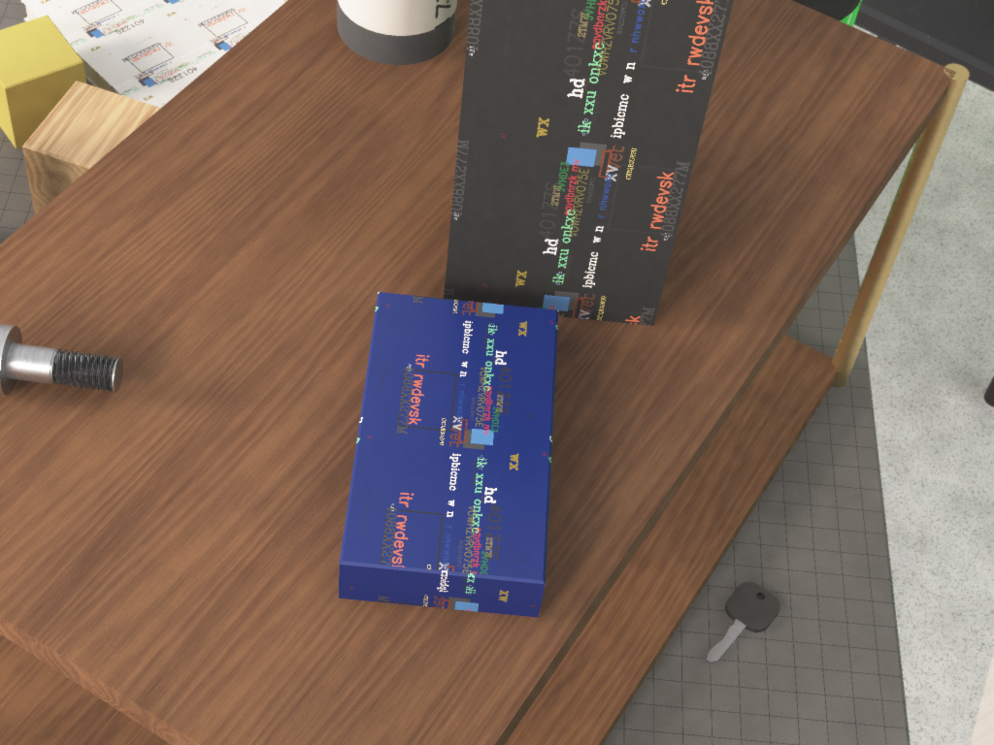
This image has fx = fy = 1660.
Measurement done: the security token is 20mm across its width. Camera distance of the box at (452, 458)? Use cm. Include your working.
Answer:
Real size ≈ 6.1 cm
Endpoints: (356, 444), (550, 464)
Size in the image = √((550 - 356)² + (464 - 444)²) = 195 px
Depth = focal length · real size / size in the image = 1660 · 6.1 / 195 = 51.9 cm
